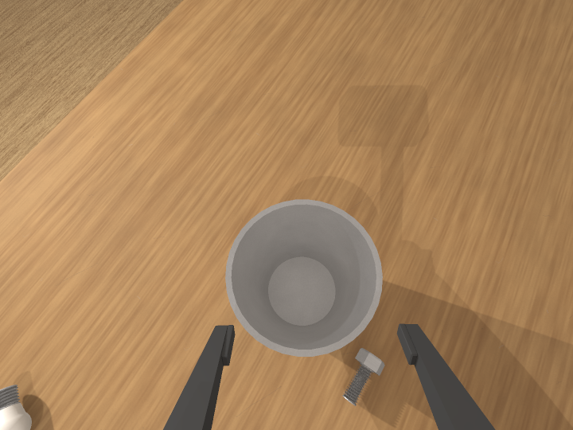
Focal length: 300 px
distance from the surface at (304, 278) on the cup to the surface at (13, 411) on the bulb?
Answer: 0.203 m or so.
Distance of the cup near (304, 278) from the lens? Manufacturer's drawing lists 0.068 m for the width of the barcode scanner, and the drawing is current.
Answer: I'd say 0.222 m.
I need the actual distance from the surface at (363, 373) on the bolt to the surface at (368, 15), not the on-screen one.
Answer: Roughly 0.346 m.
